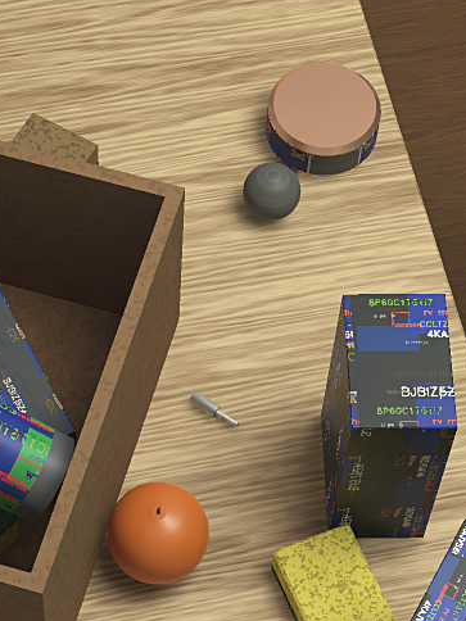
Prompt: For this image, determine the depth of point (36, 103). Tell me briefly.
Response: Point (36, 103) has a depth from the camera of 1.59 m.

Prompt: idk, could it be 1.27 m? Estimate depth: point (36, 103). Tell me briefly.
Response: The range from the camera to point (36, 103) is 1.59 m.

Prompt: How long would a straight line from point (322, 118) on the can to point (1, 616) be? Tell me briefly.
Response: Between point (322, 118) on the can and point (1, 616), the distance is 0.49 m.

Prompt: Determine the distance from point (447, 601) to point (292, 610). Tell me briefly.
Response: As the crow flies, point (447, 601) to point (292, 610) is 0.19 m.

